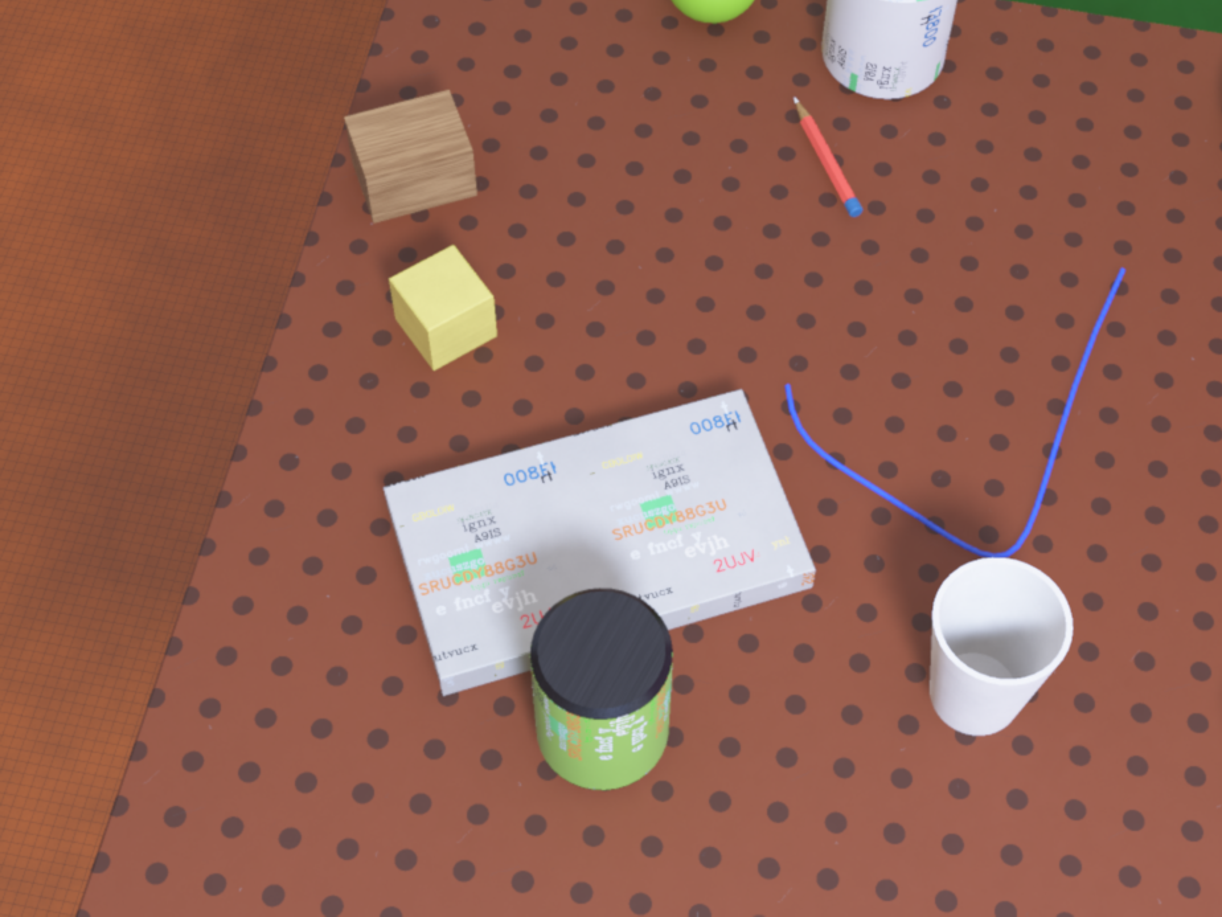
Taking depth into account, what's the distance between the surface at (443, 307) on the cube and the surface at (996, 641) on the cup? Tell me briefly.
About 384 millimetres apart.

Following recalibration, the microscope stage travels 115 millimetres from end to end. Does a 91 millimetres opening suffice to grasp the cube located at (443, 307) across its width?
Yes

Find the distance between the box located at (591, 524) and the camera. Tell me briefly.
Roughly 1188 millimetres.

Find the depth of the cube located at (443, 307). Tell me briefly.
About 1237 millimetres.

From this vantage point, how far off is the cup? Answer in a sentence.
The cup sits about 1161 millimetres away.

